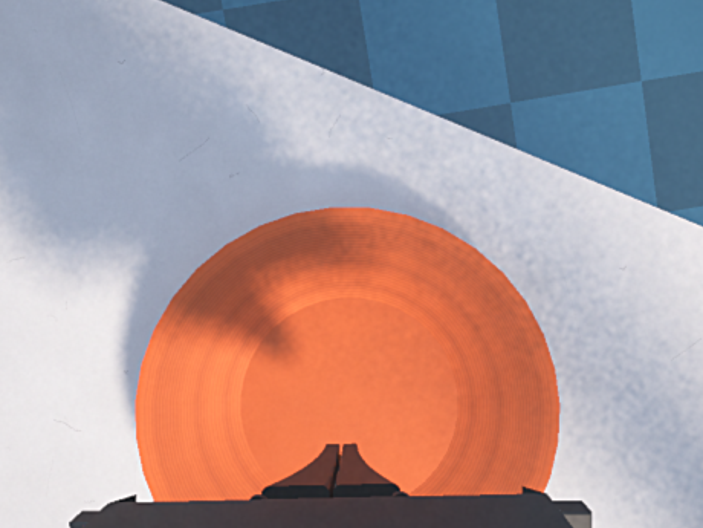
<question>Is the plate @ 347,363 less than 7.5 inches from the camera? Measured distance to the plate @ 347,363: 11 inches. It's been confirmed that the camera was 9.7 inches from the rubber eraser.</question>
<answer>no</answer>
